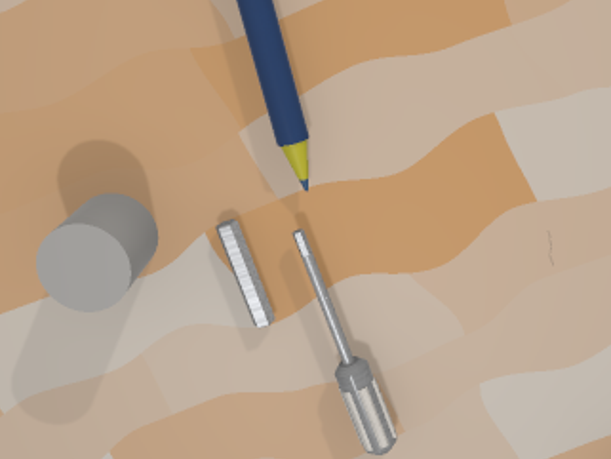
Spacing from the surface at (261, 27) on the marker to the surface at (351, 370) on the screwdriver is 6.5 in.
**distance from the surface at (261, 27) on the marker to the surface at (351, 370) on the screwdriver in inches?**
6.5 in.

